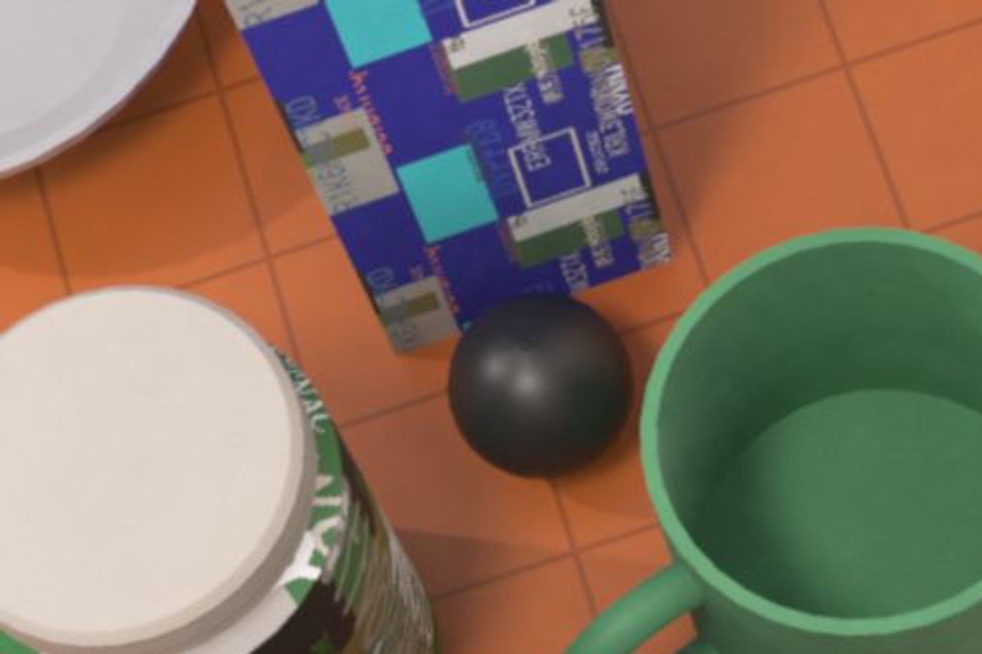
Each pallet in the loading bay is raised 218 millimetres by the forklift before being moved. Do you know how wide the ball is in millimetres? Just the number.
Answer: 39
